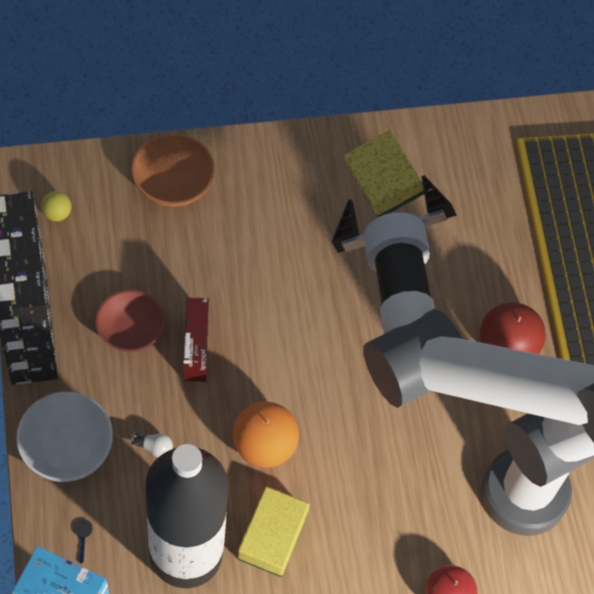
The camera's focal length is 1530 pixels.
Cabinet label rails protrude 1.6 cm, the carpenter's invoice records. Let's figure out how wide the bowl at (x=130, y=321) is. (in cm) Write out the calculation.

Distance ≈ 195.1 cm
Endpoints: (96, 321), (164, 321)
Size in the image = 164 − 96 = 68 px
Real size = distance × size in the image ÷ focal length = 195.1 × 68 ÷ 1530 = 8.7 cm
